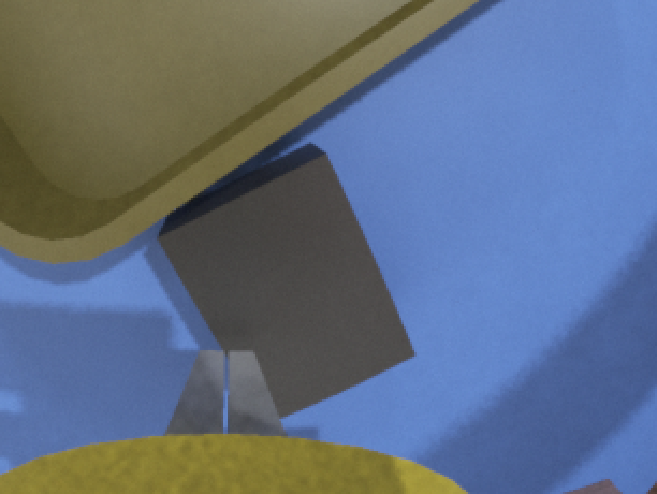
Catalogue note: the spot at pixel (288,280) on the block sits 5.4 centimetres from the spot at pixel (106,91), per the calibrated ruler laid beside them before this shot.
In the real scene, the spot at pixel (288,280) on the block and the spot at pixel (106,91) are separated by 5.4 centimetres, point to point.
